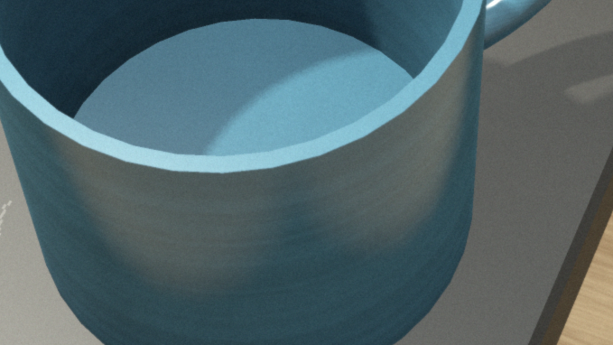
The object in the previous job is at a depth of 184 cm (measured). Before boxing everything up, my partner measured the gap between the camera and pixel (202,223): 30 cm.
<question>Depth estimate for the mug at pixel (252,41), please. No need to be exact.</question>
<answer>39 cm.</answer>
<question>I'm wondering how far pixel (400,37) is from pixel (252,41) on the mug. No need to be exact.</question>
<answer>3 cm.</answer>
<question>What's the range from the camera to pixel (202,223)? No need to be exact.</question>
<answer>30 cm.</answer>
